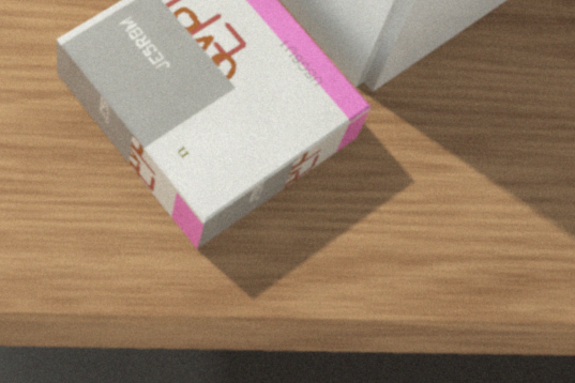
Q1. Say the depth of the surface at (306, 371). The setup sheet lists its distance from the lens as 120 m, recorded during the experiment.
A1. About 121.7 cm, going by the photo. Is 120 m a typo?

